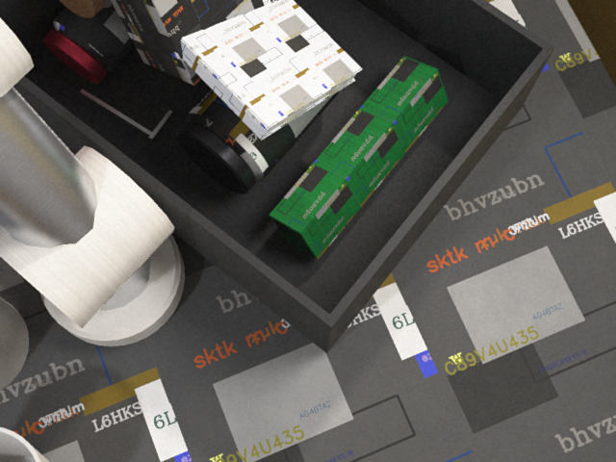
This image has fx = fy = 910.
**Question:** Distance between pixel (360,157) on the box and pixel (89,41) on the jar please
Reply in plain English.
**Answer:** From pixel (360,157) on the box to pixel (89,41) on the jar it is 26.2 centimetres.

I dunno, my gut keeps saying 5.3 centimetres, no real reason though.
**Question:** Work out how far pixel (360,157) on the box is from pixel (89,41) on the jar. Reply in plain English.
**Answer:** The Euclidean distance from pixel (360,157) on the box to pixel (89,41) on the jar measures 26.2 centimetres.

